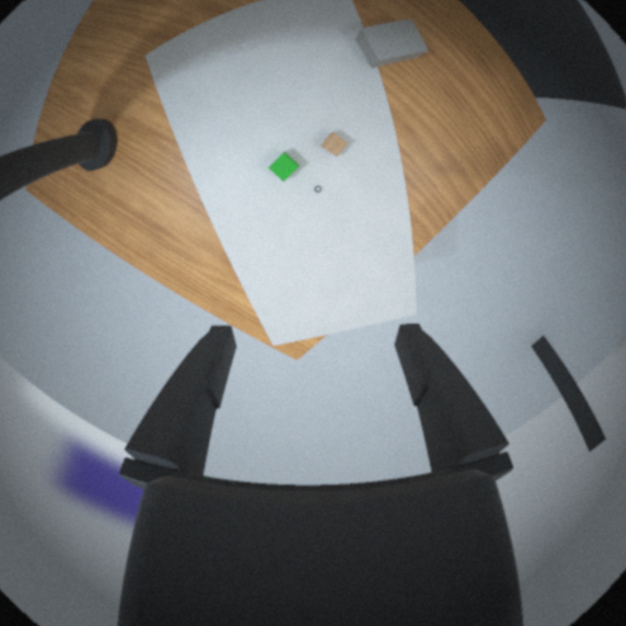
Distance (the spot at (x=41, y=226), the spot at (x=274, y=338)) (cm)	176
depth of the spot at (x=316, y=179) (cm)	33
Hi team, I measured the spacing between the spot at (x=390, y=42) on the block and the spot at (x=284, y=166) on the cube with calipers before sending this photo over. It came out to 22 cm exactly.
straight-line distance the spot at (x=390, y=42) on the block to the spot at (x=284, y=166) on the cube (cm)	22
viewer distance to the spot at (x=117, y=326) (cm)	141
